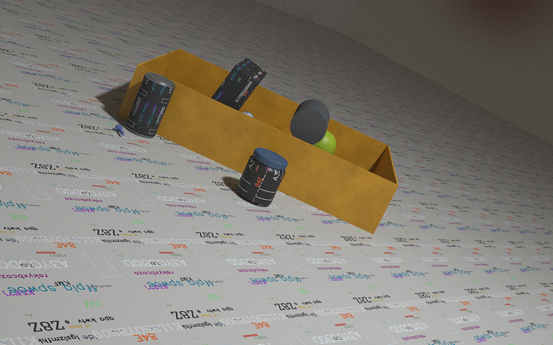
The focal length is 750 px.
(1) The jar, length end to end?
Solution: ~0.11 meters
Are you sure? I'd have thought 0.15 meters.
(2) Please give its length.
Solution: ~0.11 meters
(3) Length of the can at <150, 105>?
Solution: ~0.13 meters
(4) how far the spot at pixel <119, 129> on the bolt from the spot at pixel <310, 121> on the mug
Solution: ~0.4 meters
